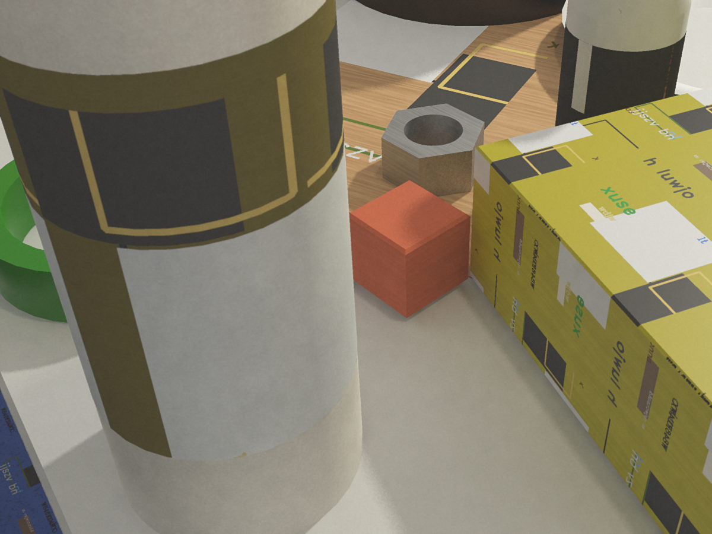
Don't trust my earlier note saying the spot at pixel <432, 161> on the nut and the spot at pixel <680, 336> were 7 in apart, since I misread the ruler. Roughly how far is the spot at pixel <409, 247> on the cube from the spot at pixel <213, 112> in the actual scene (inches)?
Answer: 5.8 in
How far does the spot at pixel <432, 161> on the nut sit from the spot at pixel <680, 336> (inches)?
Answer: 6.3 in
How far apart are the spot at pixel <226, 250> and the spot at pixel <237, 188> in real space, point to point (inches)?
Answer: 0.6 in
